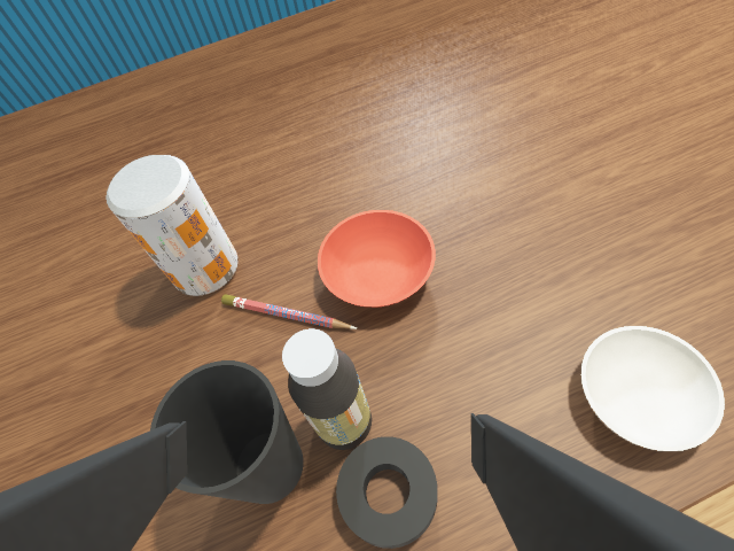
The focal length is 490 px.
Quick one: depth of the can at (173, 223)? I'd say 382 mm.
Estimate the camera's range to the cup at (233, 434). The cup at (233, 434) sits about 360 mm away.
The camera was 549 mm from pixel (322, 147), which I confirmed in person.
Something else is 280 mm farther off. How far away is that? Going by the figure you gave, it's 829 mm.
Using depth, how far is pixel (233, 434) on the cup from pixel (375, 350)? I get 127 mm.
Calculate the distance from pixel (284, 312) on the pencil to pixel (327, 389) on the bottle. Straight line: 155 mm.
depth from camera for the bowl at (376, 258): That's 452 mm.
